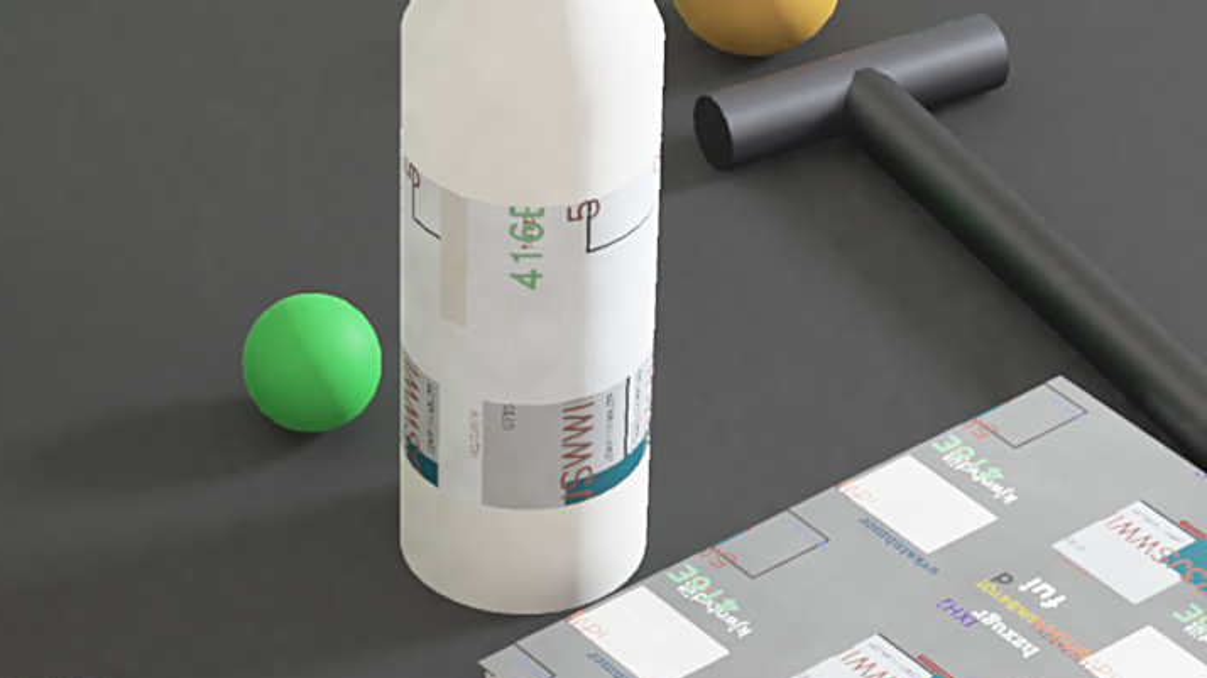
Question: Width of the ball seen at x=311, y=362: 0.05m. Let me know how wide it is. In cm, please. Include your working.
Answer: Real size ≈ 5.0 cm (your figure)
There's nothing to calculate: the width is 5.0 cm.
